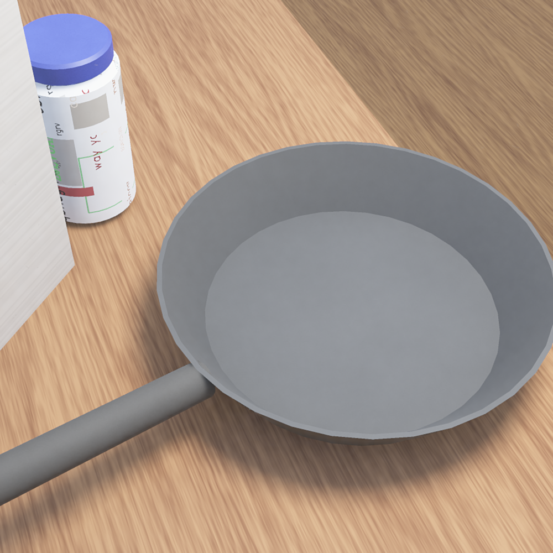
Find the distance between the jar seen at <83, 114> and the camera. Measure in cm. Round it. 54 cm
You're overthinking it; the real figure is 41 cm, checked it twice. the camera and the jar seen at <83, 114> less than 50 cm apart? yes
